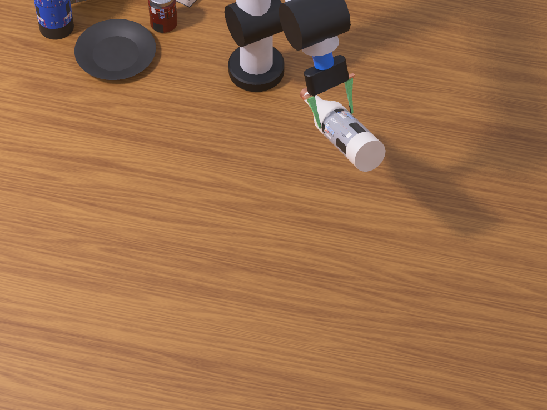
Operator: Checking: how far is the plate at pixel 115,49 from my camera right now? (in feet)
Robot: 11.9 ft
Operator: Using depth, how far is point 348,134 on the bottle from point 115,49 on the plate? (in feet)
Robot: 2.6 ft
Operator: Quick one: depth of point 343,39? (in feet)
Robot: 12 ft
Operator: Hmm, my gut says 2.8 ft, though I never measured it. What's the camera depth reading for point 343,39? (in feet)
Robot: 12 ft
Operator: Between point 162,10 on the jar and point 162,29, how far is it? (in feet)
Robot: 0.2 ft
